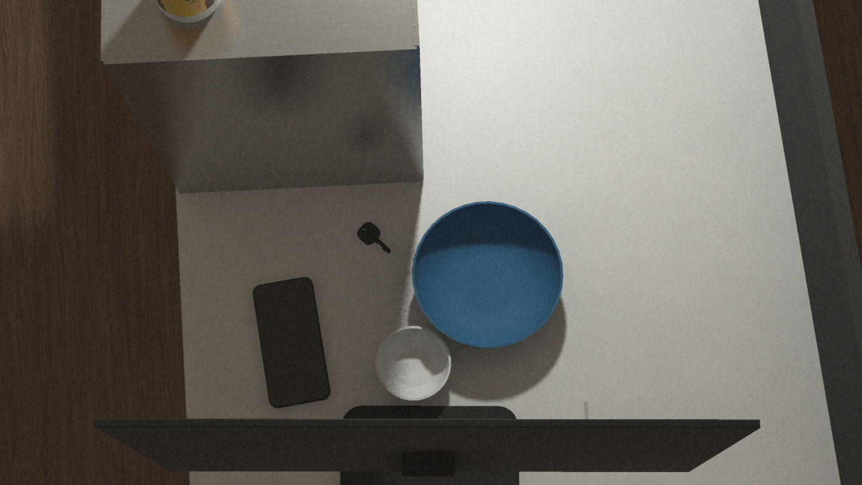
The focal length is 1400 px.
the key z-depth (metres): 1.8
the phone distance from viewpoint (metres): 1.76
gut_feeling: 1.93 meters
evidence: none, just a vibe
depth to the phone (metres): 1.76
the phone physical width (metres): 0.08
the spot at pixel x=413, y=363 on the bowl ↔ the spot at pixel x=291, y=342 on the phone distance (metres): 0.16
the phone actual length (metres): 0.16
